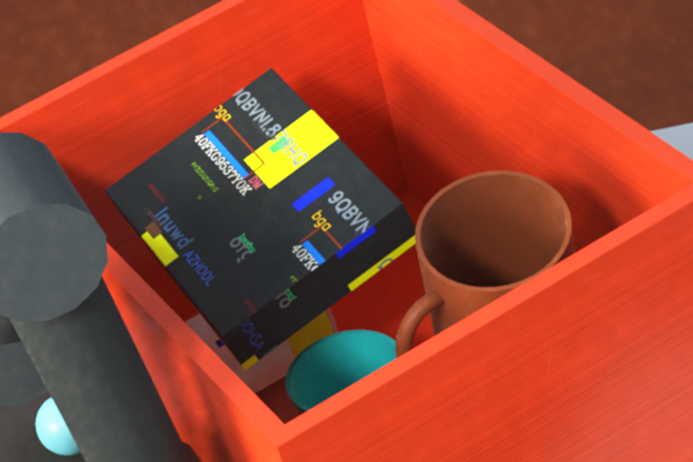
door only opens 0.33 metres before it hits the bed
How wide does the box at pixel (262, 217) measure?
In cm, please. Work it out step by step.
Distance ≈ 137.6 cm
Opposite edges: (174, 281), (350, 149)
Apparent size = sqrt((350 - 174)^2 + (281 - 149)^2) = 220 px
Focal length ≈ 2180 px
Physical size = distance * apparent size / focal length = 137.6 * 220 / 2180 = 13.9 cm
